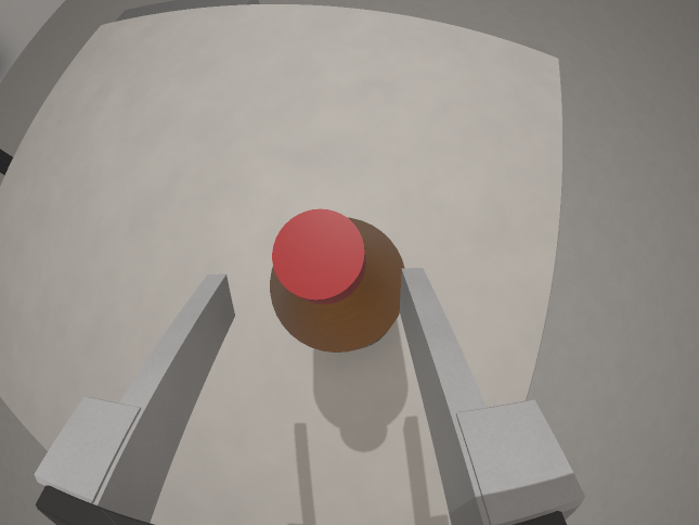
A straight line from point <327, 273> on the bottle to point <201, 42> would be 45.8 cm long.
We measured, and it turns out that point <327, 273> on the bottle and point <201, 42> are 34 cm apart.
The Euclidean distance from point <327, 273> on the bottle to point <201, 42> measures 34 cm.
